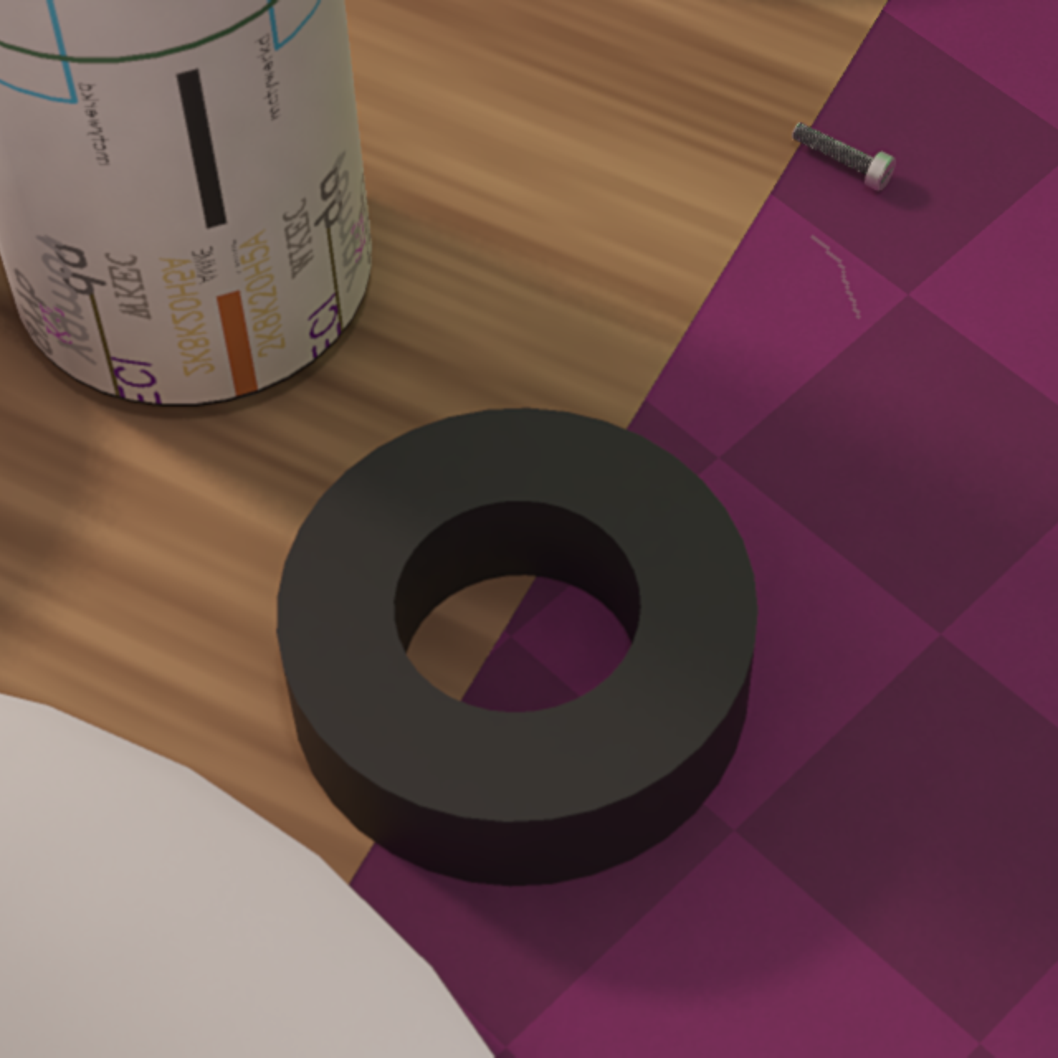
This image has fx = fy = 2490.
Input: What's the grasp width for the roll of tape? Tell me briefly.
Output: Just about 0.06 metres.
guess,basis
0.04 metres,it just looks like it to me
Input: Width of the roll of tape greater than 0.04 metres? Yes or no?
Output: yes
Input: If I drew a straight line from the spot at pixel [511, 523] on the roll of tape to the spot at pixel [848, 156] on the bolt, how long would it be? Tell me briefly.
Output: Approximately 0.09 metres.
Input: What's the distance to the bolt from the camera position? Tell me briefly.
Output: Maybe 0.38 metres.
